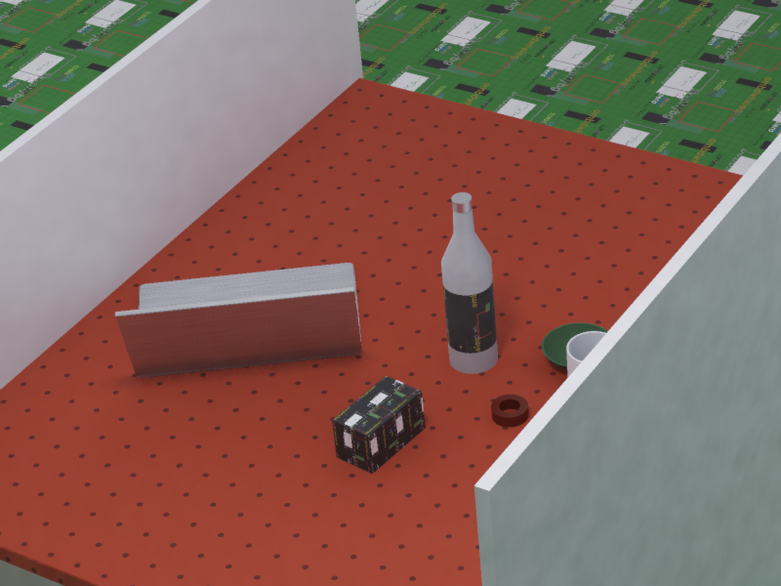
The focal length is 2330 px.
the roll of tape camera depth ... 347 cm.
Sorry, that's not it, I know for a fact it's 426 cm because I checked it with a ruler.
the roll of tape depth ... 426 cm.
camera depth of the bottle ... 430 cm.
